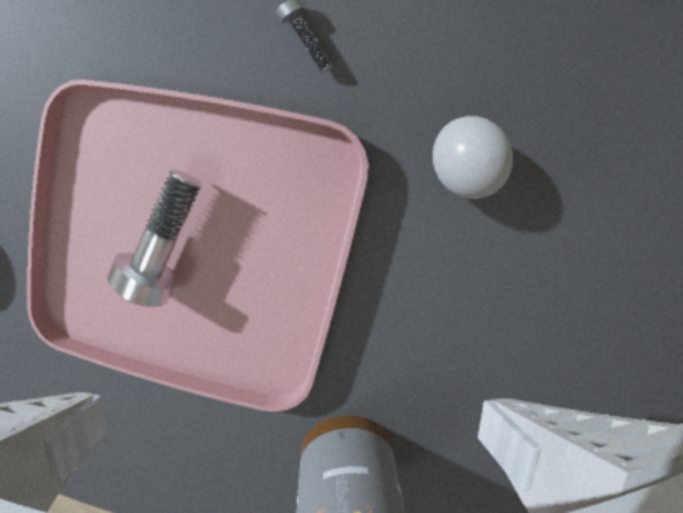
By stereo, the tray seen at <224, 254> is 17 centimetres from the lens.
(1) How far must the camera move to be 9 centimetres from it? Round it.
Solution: 8 centimetres
